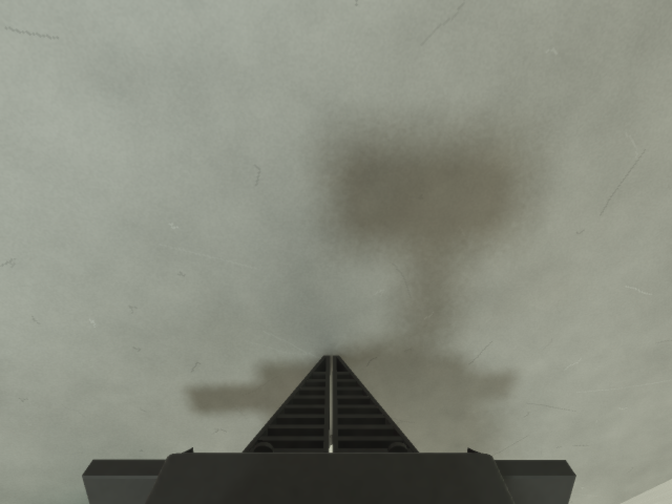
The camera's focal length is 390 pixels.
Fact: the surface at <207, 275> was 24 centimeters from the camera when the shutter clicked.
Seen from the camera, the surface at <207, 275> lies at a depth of 24 centimeters.
